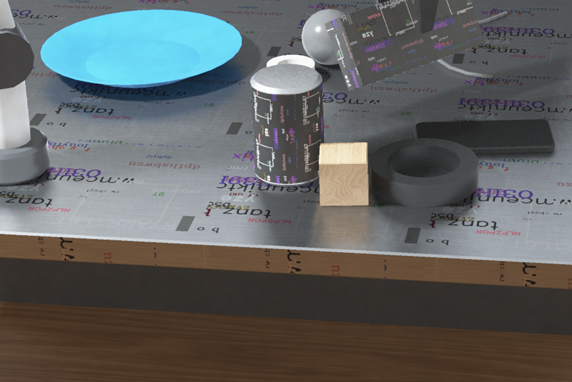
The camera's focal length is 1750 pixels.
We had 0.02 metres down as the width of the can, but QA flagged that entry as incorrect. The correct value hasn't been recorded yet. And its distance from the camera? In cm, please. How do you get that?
Actual size ≈ 7.2 cm
Edges: (252, 126), (323, 123)
Size in pixels = sqrt((323 - 252)^2 + (126 - 123)^2) = 71 px
Distance = focal length * actual size / size in pixels = 1750 * 7.2 / 71 = 177.5 cm
